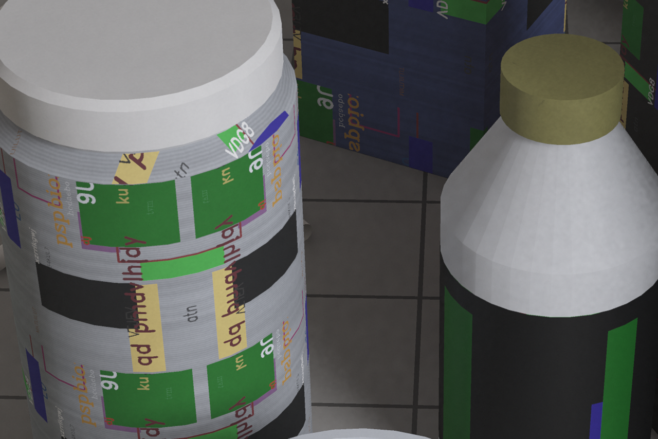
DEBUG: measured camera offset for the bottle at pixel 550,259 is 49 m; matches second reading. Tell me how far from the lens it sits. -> About 49 centimetres, going by the photo. Is 49 m a typo?
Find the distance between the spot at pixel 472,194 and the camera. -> 50.1 centimetres
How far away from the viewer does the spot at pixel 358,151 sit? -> 69.6 centimetres
